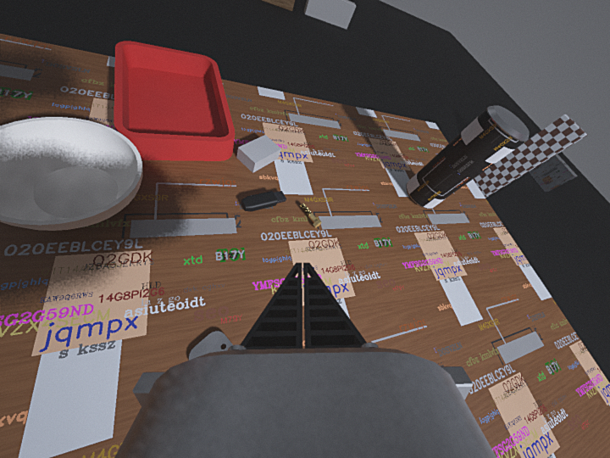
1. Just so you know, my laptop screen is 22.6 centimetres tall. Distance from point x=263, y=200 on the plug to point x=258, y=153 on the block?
6.1 centimetres
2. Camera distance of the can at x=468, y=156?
26.8 centimetres
